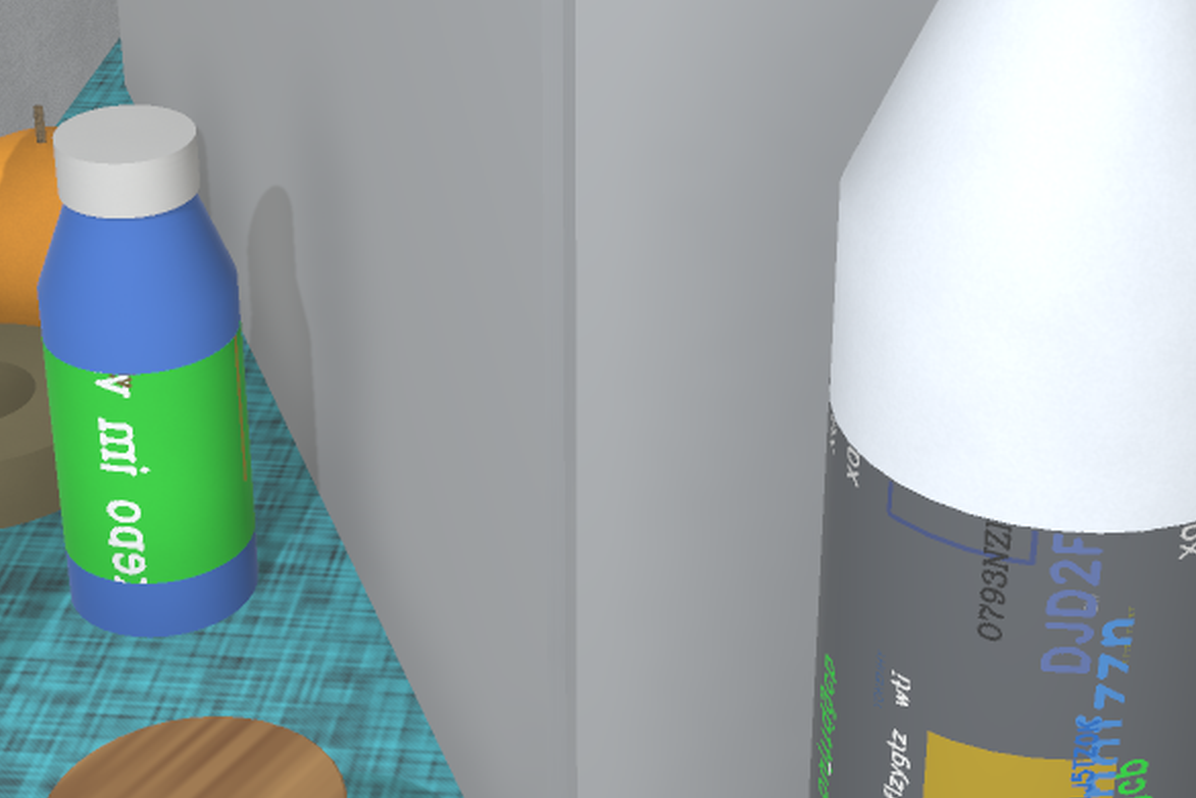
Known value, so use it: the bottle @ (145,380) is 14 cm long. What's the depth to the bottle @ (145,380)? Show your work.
Real size = 14.0 cm (given)
Opposite edges: (119, 107), (172, 633)
Size in the image = √((172 - 119)² + (633 - 107)²) = 529 px
Focal length ≈ 2590 px
Distance from the camera = focal length · real size / size in the image = 2590 · 14.0 / 529 = 68.5 cm
